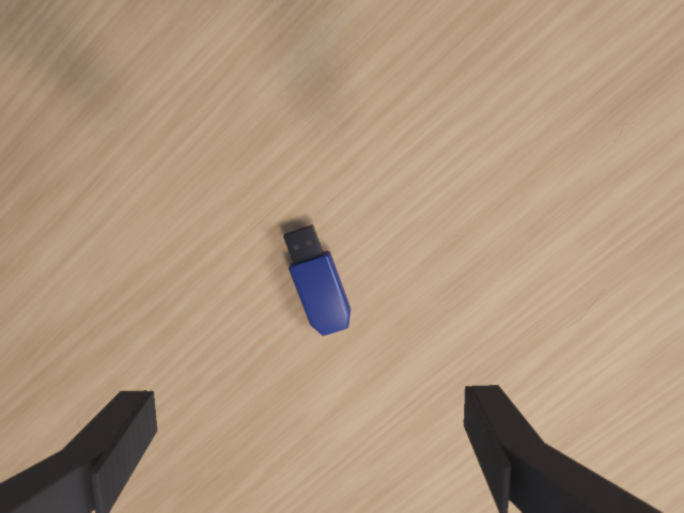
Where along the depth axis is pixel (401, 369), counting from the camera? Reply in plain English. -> In camera coordinates, pixel (401, 369) has a depth of 23.7 centimetres.
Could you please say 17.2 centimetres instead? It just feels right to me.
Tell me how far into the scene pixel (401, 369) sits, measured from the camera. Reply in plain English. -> The distance from the camera to pixel (401, 369) is 23.7 centimetres.
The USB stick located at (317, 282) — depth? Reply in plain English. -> The distance between the lens and the USB stick located at (317, 282) is 22 centimetres.
